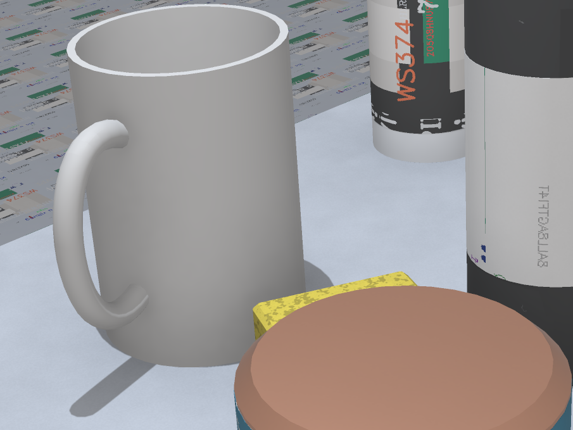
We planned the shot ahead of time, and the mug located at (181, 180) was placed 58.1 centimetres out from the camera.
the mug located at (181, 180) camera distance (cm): 58.1
